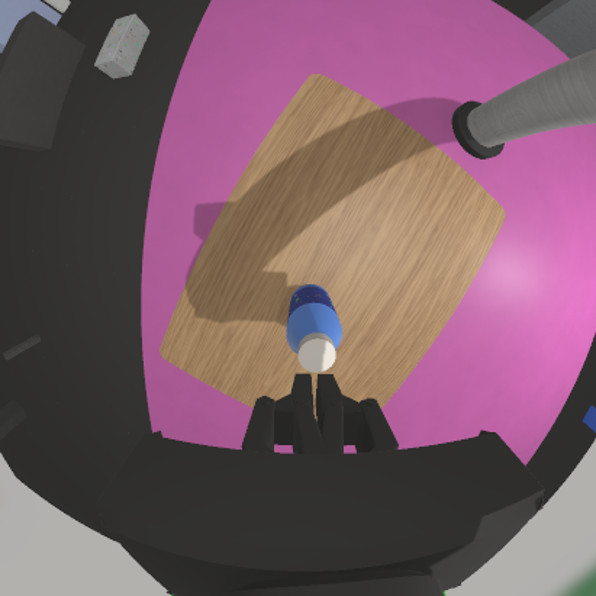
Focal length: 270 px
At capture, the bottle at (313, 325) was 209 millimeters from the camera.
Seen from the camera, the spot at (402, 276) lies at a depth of 314 millimeters.
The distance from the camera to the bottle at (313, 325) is 209 millimeters.
